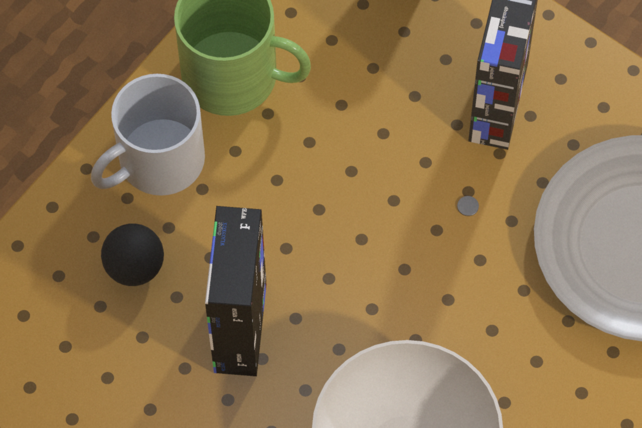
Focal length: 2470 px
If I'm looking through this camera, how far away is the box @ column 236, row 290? 2.06 m
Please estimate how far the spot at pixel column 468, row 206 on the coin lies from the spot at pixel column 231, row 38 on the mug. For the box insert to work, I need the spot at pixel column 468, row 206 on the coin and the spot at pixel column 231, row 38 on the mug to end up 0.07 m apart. 0.28 m
